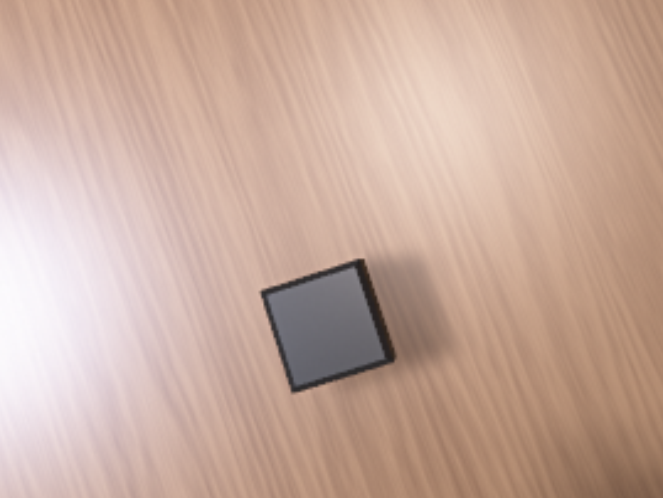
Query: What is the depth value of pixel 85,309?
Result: Approximately 9.3 inches
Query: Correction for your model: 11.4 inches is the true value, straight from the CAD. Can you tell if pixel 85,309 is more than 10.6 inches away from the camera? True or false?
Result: True
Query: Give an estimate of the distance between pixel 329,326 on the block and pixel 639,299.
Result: Approximately 3.2 inches
